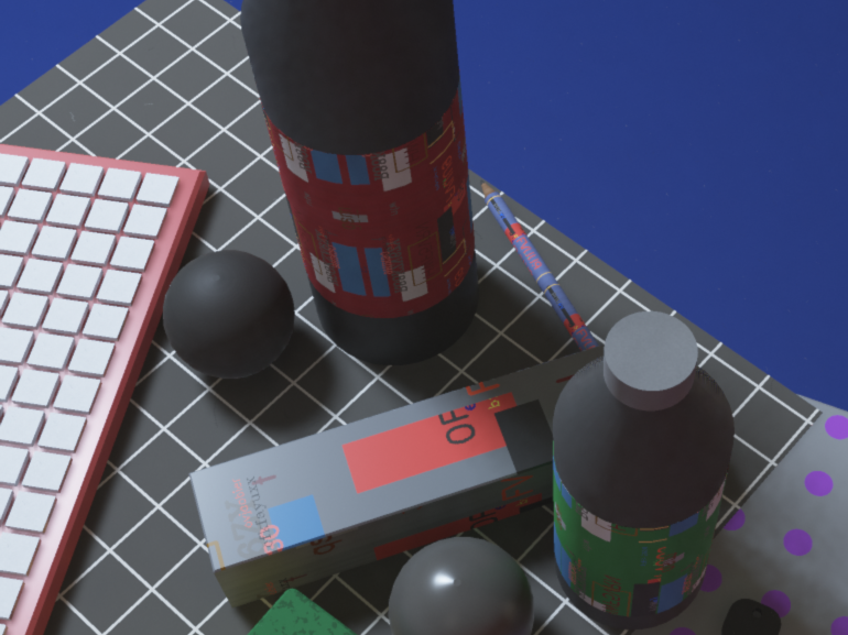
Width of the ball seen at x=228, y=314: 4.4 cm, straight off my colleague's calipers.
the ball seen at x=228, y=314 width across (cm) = 4.4
